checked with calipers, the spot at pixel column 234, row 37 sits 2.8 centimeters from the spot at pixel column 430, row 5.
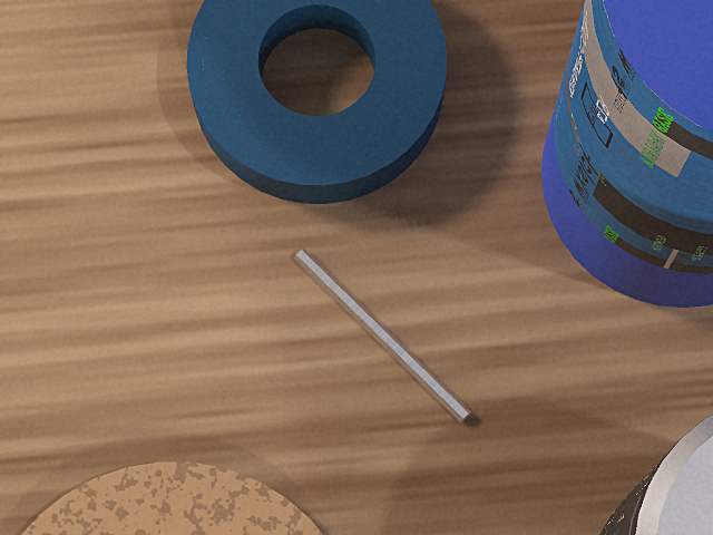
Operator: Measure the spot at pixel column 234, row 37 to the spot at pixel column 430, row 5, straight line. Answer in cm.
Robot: 2.8
